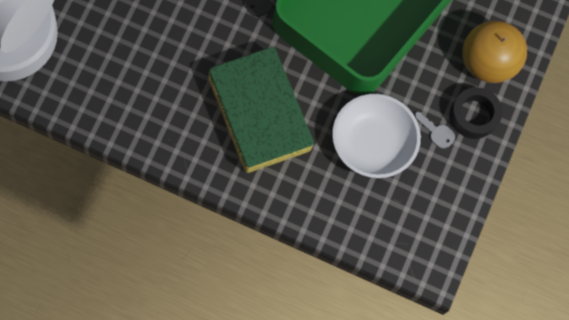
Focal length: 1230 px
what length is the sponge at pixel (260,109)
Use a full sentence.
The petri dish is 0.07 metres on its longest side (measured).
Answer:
The true length of the sponge at pixel (260,109), not its pixel size, is 0.11 metres.
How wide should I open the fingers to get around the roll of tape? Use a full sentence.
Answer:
In reality, the roll of tape is 0.05 metres wide.
